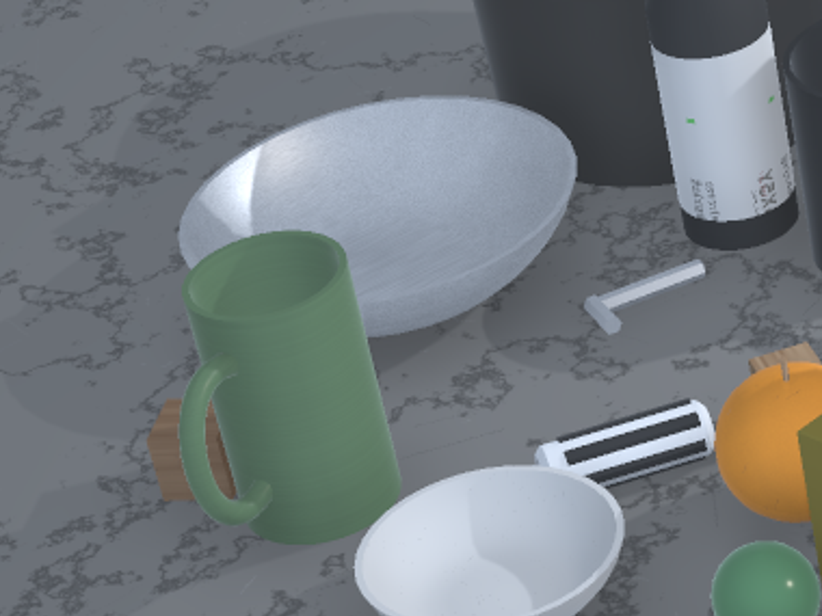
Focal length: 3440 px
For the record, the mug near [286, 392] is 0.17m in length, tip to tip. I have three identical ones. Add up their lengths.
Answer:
0.51m
